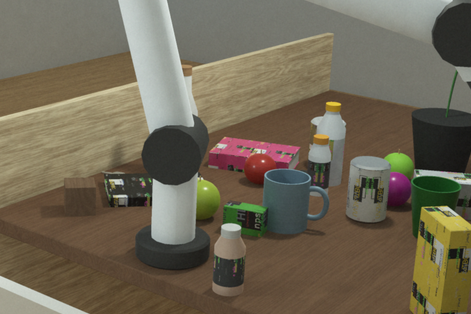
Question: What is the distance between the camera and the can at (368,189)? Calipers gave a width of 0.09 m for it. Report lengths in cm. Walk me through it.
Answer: True size = 9.0 cm, as given
Endpoints: (348, 187), (388, 191)
Size in pixels = √((388 − 348)² + (191 − 187)²) = 40 px
Focal length ≈ 930 px
Depth = focal length × true size ÷ size in pixels = 930 × 9.0 ÷ 40 = 209.2 cm
